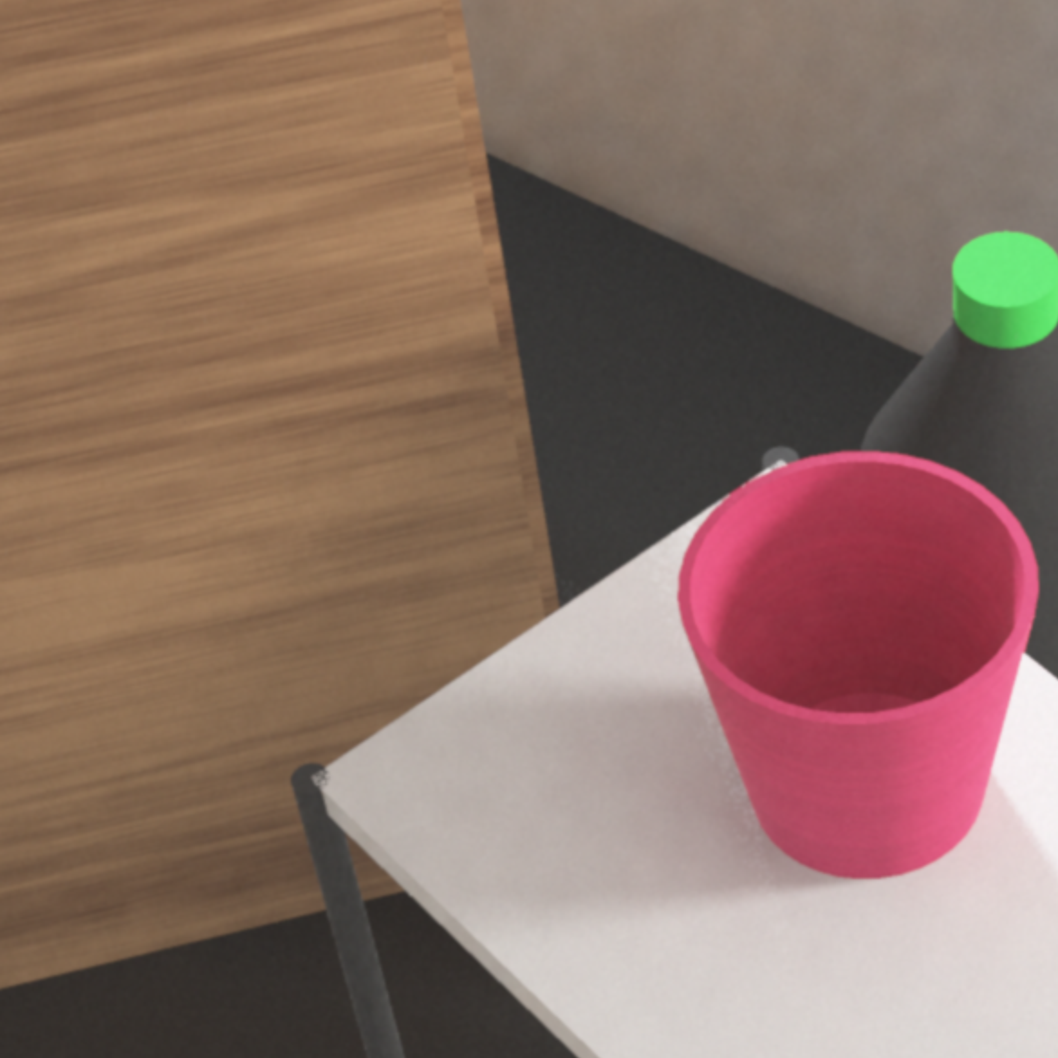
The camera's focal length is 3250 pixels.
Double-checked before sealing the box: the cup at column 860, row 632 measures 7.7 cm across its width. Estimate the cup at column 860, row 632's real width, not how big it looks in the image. 7.7 cm
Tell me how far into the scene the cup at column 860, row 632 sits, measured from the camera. 80 cm
